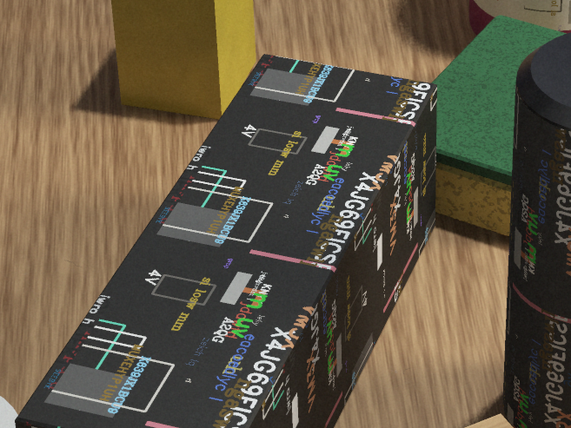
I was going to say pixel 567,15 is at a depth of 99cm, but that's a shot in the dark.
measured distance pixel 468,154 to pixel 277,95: 8cm
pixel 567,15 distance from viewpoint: 83cm
